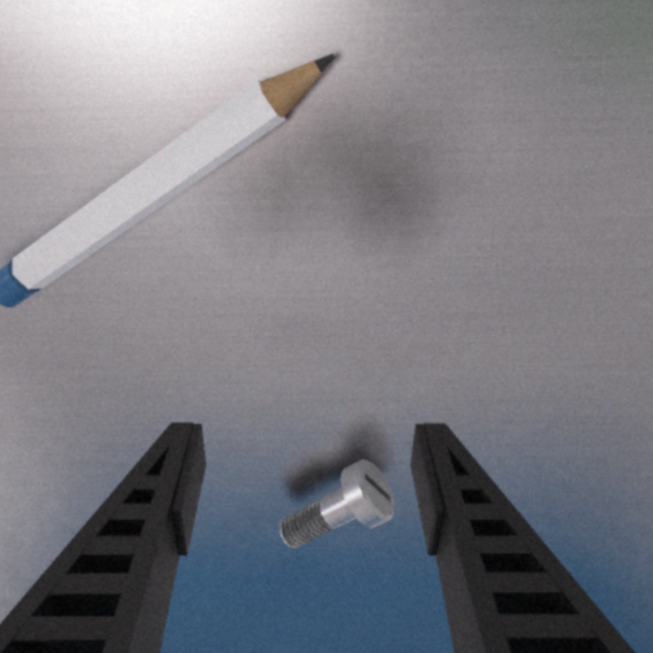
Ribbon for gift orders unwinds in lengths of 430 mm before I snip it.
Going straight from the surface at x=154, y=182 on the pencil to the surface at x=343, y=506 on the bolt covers 107 mm.
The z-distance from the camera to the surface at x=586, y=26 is 118 mm.
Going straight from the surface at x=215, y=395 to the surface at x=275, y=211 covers 61 mm.
